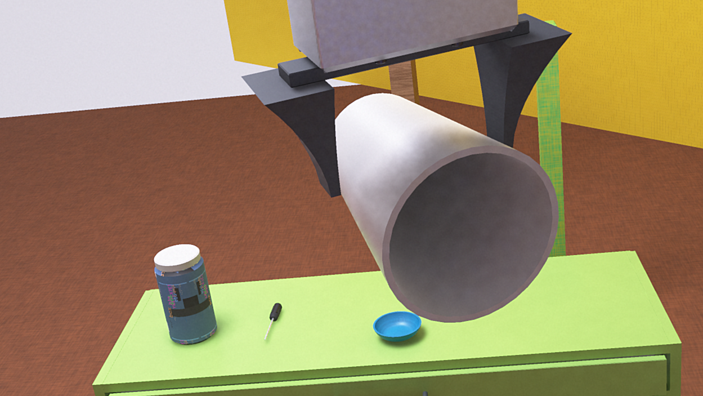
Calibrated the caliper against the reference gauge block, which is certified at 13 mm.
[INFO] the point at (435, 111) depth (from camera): 3880 mm.
